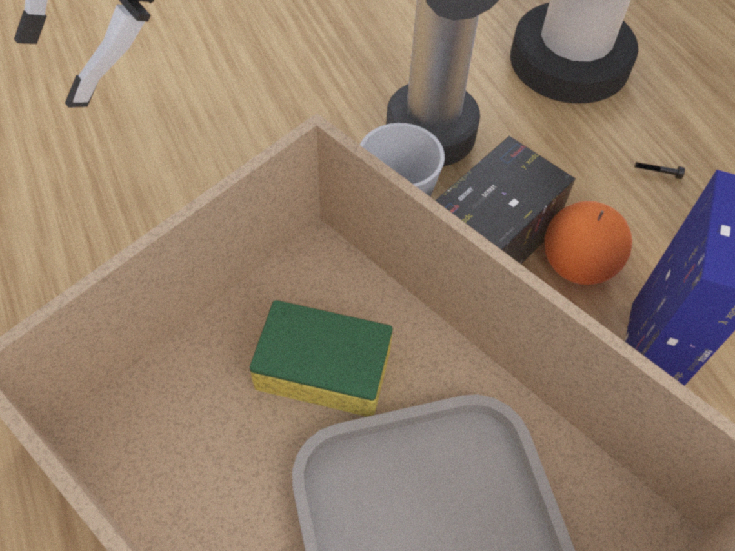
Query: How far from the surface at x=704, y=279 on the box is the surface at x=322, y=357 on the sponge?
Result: 259 millimeters
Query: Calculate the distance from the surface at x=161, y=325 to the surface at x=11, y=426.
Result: 160 millimeters
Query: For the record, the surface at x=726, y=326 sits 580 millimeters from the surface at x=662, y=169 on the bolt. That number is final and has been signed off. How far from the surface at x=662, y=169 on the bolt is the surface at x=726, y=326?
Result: 580 millimeters
